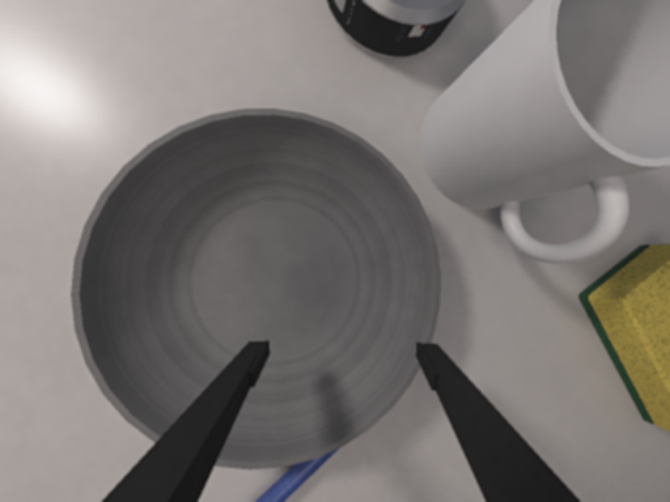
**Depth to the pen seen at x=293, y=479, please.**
156 millimetres

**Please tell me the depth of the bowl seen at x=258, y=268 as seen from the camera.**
162 millimetres

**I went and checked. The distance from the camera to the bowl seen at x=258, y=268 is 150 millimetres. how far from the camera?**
150 millimetres

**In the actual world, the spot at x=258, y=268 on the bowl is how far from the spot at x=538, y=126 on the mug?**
134 millimetres

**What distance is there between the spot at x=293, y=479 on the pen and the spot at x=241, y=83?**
210 millimetres

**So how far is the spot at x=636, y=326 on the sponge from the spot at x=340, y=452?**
188 millimetres

